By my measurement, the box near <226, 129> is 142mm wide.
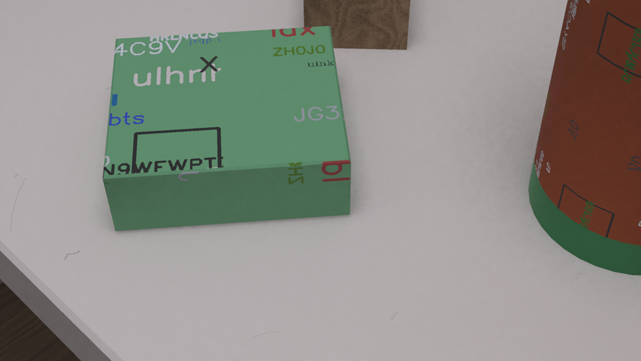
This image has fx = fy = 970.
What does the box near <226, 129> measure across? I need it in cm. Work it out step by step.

True size ≈ 14.2 cm (your figure)
Answer: 14.2 cm
